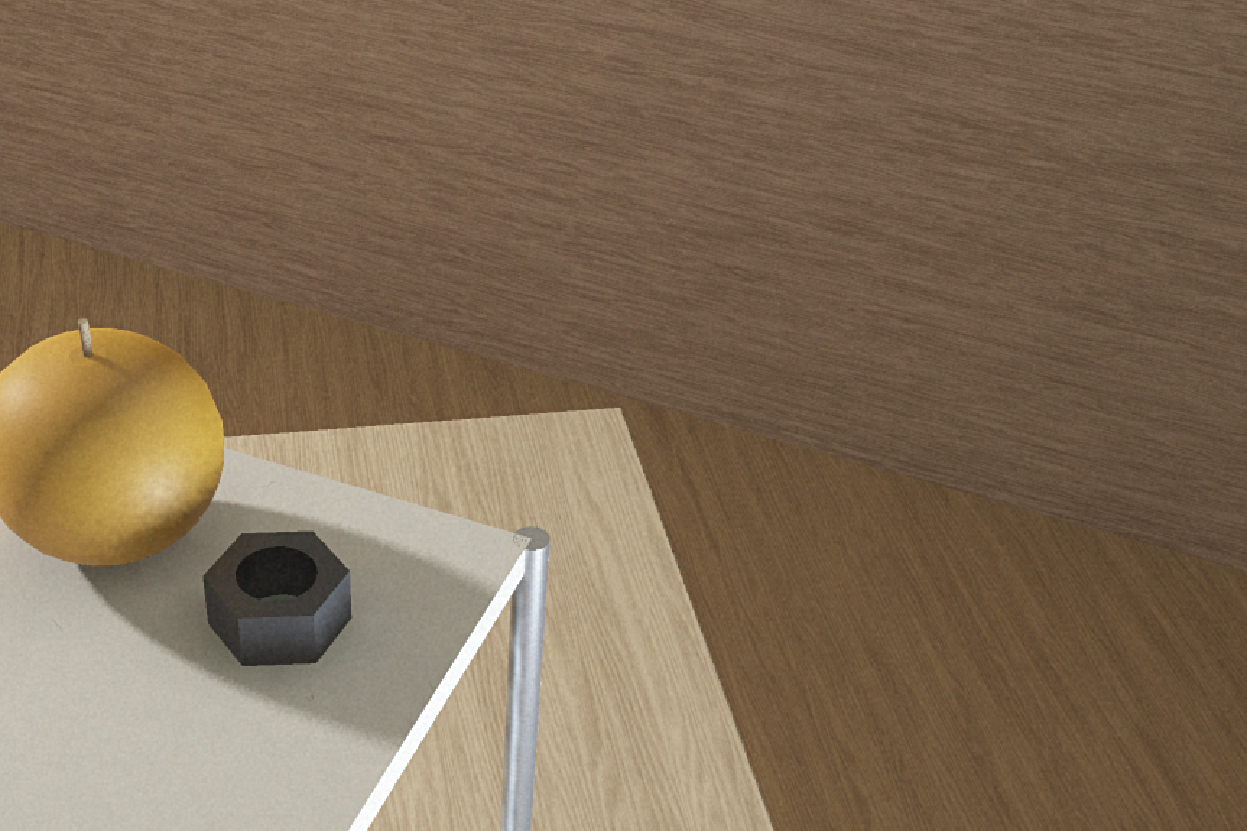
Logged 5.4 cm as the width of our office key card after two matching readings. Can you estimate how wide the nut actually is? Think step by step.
Distance from the camera ≈ 43.6 cm
Opposite edges: (205, 601), (349, 595)
Span in pixels = √((349 - 205)² + (601 - 595)²) = 144 px
Focal length ≈ 1720 px
Physical span = distance from the camera × span in pixels / focal length = 43.6 × 144 / 1720 = 3.7 cm
